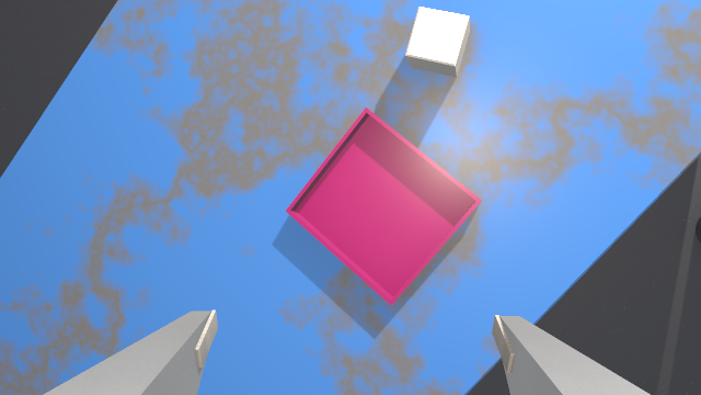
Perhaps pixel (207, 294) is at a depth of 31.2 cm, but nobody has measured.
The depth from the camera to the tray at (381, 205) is 44.1 cm.
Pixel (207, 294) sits 49 cm from the camera.
